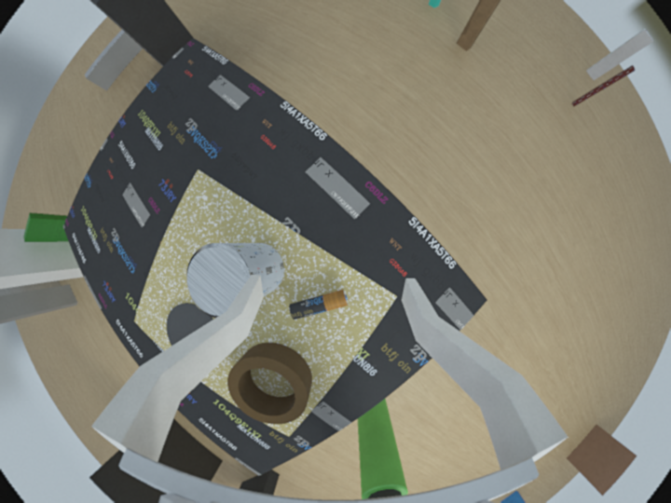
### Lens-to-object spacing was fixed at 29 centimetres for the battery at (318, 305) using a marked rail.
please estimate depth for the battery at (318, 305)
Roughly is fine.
29 centimetres

